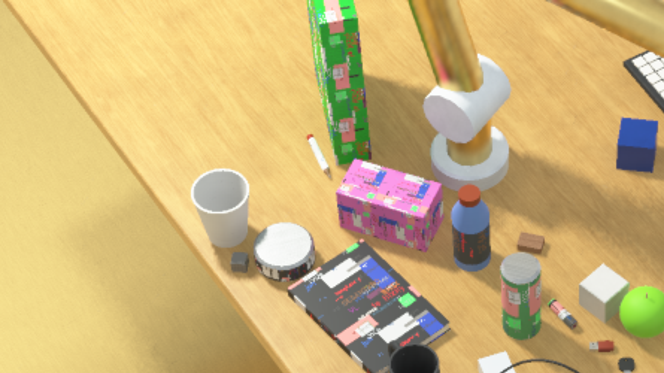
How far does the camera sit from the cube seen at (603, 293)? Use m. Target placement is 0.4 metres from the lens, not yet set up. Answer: Along the camera's viewing axis, the cube seen at (603, 293) is 3.1 metres out.
